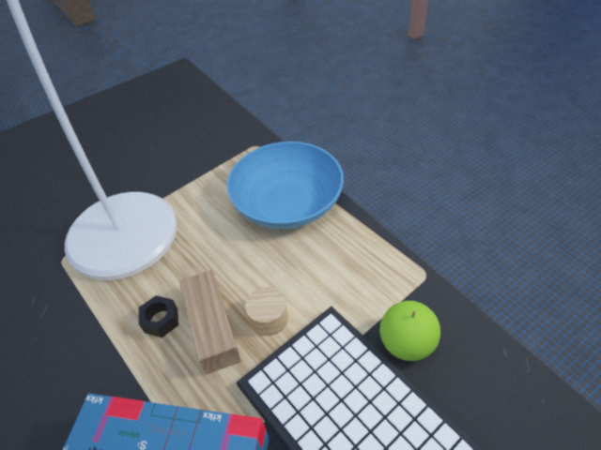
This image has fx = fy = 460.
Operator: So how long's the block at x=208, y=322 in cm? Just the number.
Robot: 11
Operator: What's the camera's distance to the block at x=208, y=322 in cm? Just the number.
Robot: 48
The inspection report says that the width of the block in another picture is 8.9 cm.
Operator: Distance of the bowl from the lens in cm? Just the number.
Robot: 65
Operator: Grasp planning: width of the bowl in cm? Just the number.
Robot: 15
